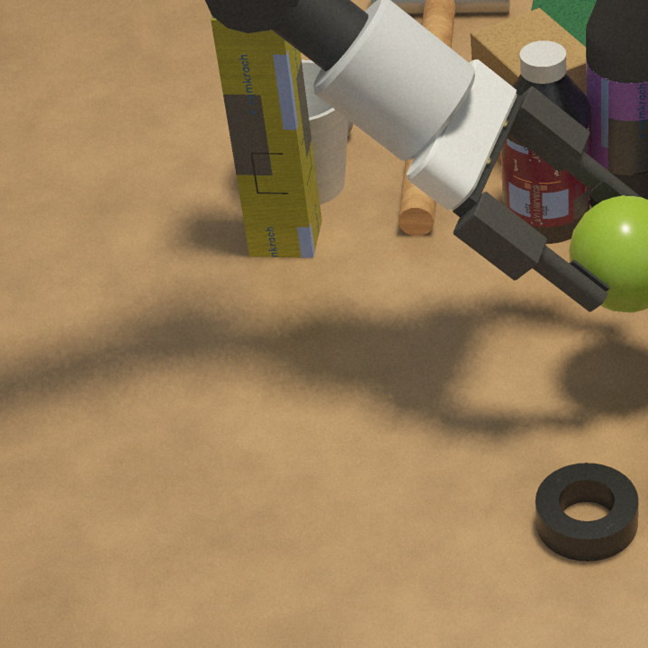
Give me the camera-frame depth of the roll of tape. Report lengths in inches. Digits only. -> 40.9
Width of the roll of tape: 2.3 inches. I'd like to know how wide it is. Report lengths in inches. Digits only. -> 2.3
